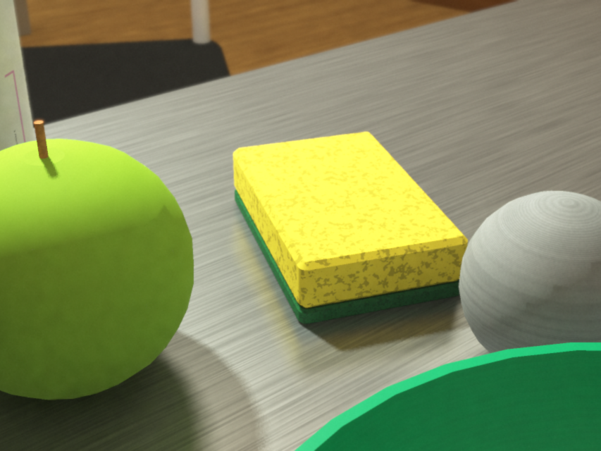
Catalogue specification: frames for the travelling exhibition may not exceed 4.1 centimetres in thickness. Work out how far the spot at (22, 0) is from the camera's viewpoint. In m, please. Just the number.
2.846
